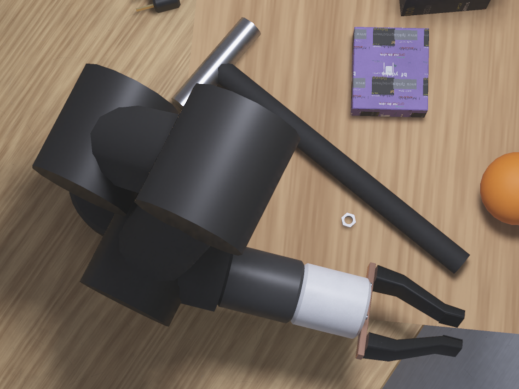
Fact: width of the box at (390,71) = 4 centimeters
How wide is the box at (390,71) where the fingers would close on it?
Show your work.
Physical span = 4.0 cm (from the question)
No estimate is needed, so the answer is 4.0 cm.
